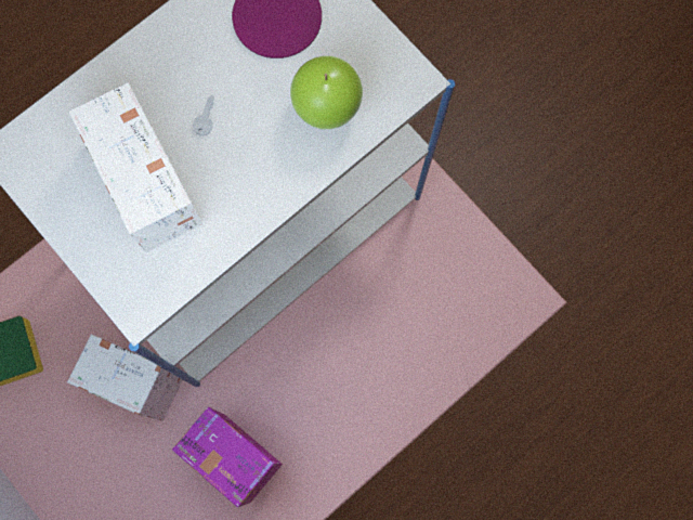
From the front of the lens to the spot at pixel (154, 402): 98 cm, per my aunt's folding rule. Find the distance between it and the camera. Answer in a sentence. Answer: The camera is 98 cm from the spot at pixel (154, 402).
